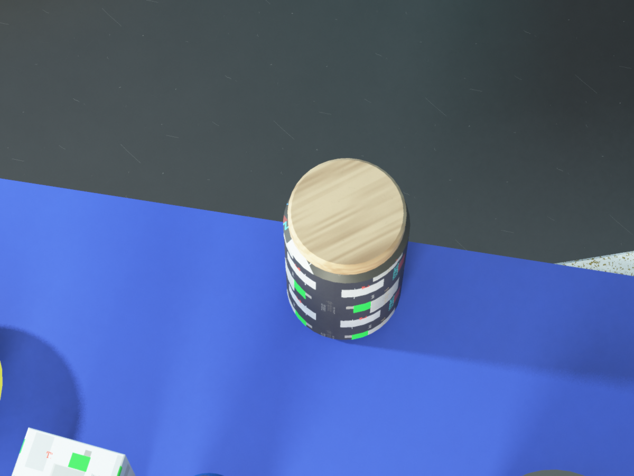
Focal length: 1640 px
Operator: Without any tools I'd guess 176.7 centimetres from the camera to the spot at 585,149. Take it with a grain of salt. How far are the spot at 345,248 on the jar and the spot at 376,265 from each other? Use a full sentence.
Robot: The straight-line distance between the spot at 345,248 on the jar and the spot at 376,265 is 2.3 centimetres.
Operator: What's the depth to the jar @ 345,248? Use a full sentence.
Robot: The distance between the lens and the jar @ 345,248 is 101.6 centimetres.
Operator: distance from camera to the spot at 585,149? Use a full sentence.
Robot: Relative to the camera, the spot at 585,149 sits at a depth of 200.3 centimetres.
